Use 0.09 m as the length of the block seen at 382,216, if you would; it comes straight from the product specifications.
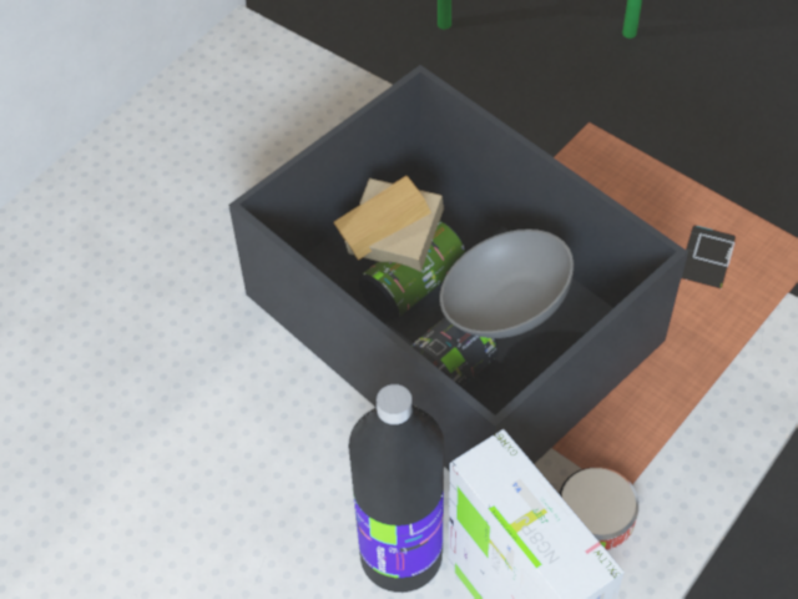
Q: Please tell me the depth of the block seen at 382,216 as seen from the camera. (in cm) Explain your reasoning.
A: Physical span = 9.0 cm, as given
Opposite edges: (346, 240), (419, 194)
Span in the image = sqrt((419 - 346)^2 + (240 - 194)^2) = 86 px
Focal length ≈ 1330 px
Distance from the camera = focal length * physical span / span in the image = 1330 * 9.0 / 86 = 139.2 cm
